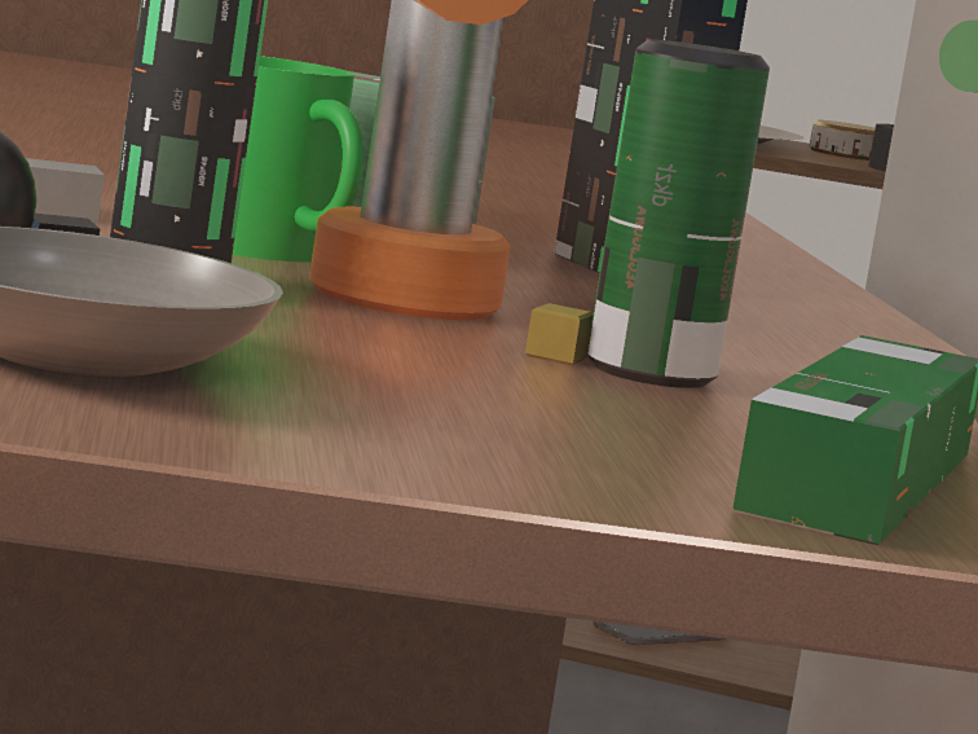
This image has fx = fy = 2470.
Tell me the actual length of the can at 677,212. The span of the can at 677,212 along its longest direction is 135 mm.
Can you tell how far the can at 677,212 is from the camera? The range from the camera to the can at 677,212 is 967 mm.
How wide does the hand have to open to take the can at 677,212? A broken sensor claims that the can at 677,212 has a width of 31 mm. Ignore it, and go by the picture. For the can at 677,212, the width is 52 mm.
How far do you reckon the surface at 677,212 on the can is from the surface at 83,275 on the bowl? The Euclidean distance from the surface at 677,212 on the can to the surface at 83,275 on the bowl measures 235 mm.
